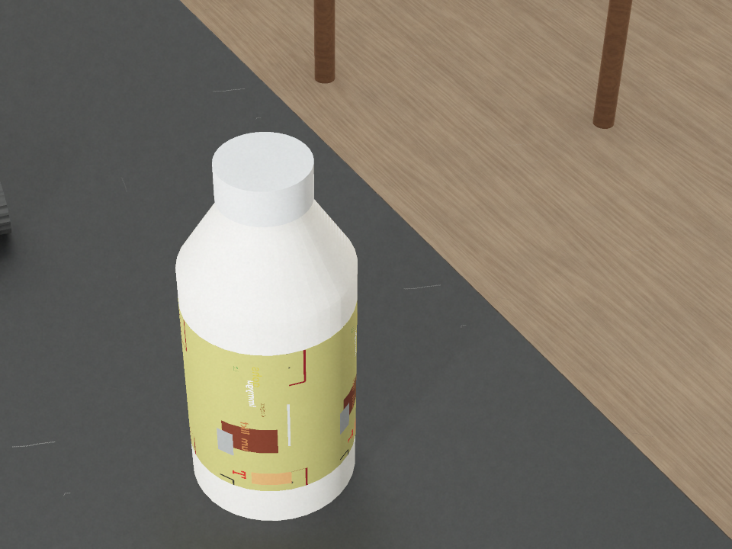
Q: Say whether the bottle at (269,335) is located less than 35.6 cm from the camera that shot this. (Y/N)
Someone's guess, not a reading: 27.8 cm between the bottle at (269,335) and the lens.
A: N
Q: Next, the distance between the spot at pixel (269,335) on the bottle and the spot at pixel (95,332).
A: about 14.6 cm
